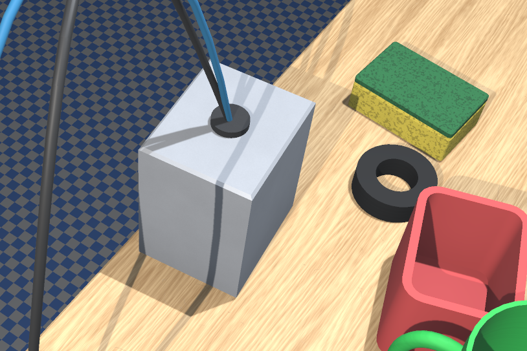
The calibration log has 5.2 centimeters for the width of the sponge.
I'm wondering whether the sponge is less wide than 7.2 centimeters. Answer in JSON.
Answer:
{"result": true}
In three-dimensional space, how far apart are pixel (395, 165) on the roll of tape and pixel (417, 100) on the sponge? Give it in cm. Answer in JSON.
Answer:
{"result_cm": 4.5}
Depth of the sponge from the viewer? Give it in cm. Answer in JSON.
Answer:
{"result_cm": 54.3}
